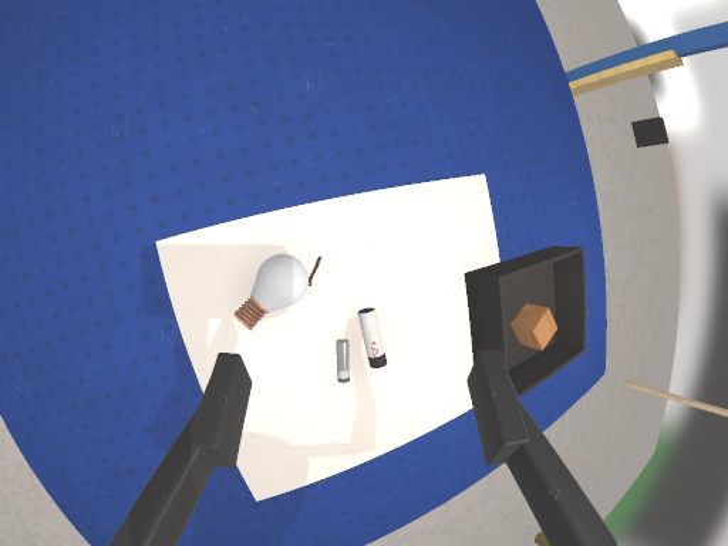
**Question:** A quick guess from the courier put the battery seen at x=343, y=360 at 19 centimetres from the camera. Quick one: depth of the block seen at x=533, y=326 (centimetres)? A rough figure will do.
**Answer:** 45 centimetres

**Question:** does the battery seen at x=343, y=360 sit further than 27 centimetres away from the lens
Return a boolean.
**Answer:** true

